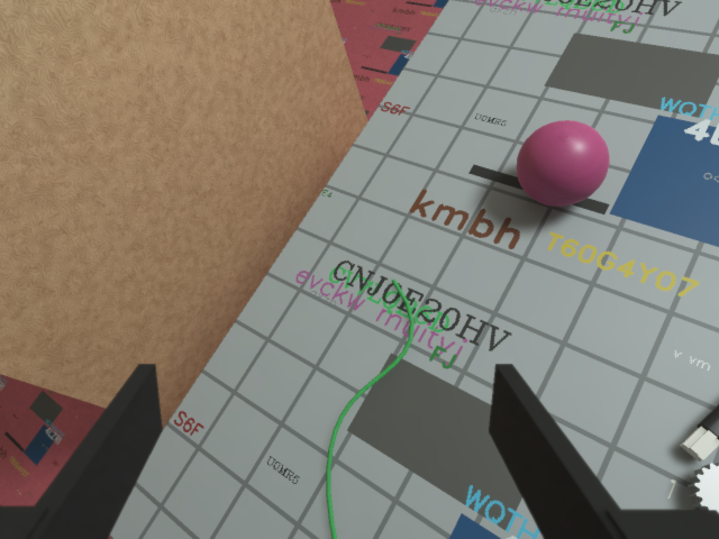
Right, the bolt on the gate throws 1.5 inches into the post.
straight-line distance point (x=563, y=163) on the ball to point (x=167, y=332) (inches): 27.5
